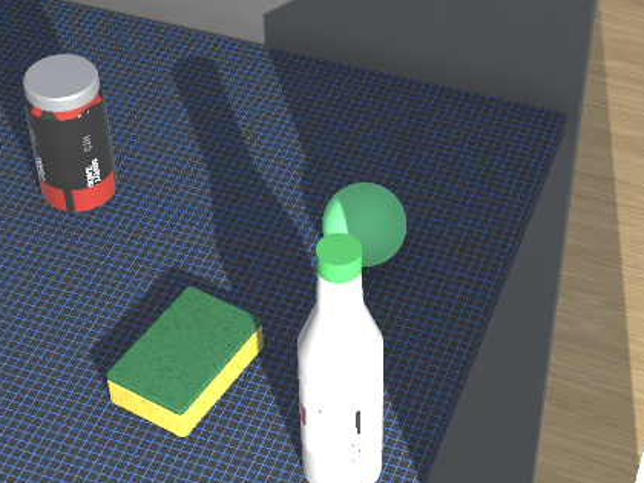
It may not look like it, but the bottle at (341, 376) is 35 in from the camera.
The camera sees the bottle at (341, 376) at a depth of 35 in.
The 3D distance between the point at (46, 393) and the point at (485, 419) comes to 24 in.
